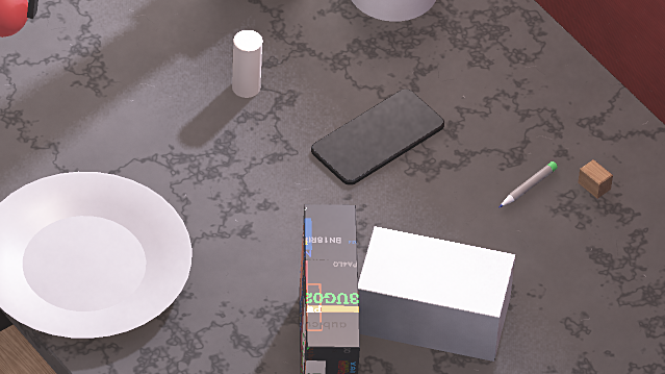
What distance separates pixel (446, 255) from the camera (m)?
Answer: 4.5 meters.
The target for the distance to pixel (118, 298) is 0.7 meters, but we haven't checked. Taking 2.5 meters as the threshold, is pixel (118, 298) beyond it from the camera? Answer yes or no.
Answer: Yes.
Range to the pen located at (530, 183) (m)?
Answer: 4.7 meters.
